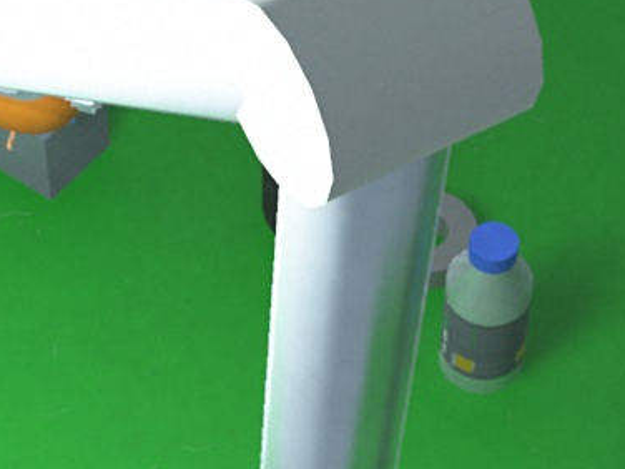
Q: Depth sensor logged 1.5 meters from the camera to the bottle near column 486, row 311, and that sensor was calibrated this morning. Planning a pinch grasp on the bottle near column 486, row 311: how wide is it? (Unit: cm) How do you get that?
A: Distance ≈ 150.0 cm, as given
Endpoints: (445, 302), (527, 313)
Span in the image = √((527 - 445)² + (313 - 302)²) = 83 px
Focal length ≈ 2420 px
Real span = distance × span in the image / focal length = 150.0 × 83 / 2420 = 5.1 cm
